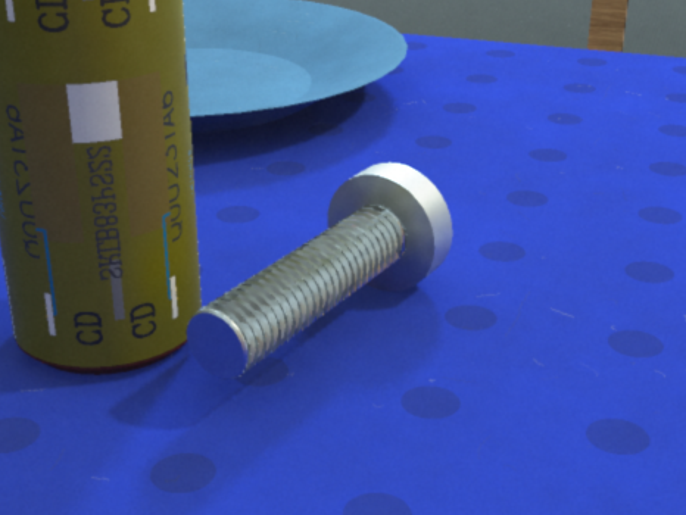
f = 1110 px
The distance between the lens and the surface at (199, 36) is 58.7 cm.
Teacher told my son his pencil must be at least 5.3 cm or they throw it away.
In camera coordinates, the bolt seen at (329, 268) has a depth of 30.3 cm.
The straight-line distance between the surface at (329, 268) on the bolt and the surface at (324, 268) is 0.3 cm.
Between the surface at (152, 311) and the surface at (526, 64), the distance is 33.2 cm.
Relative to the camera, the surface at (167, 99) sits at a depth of 27.5 cm.
